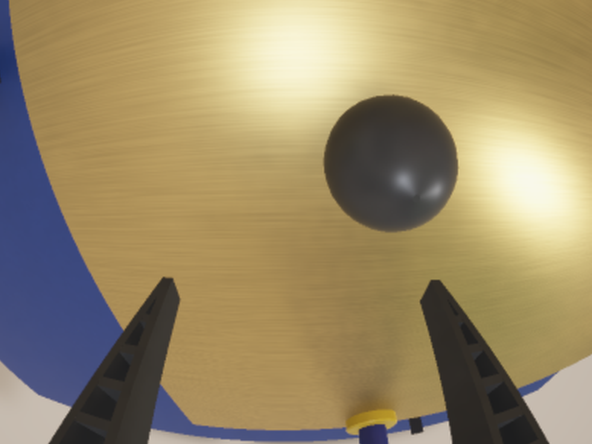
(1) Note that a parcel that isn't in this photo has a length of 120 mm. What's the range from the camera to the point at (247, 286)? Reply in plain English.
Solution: Close to 233 mm.
